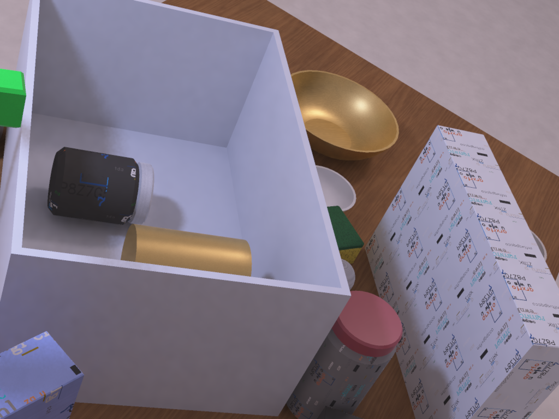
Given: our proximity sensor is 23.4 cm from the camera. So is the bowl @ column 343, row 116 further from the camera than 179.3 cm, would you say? No
